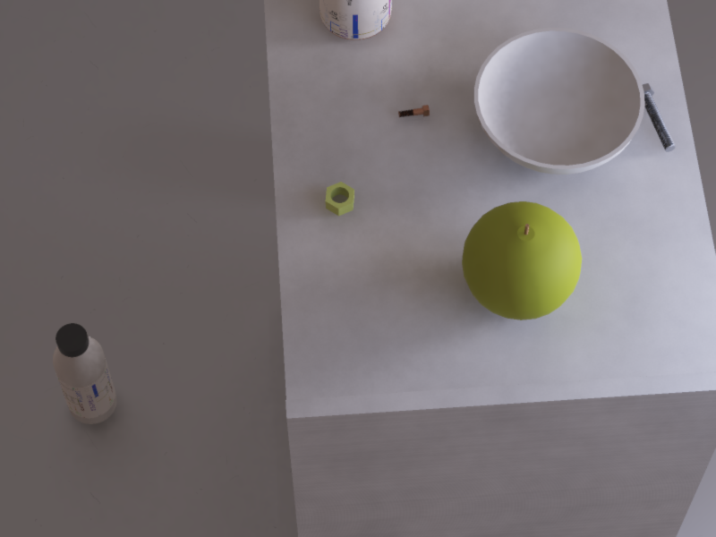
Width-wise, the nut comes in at 0.02 m.
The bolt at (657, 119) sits 1.26 m from the camera.
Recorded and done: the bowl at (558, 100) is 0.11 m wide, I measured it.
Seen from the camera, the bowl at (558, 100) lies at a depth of 1.18 m.
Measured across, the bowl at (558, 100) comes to 0.11 m.
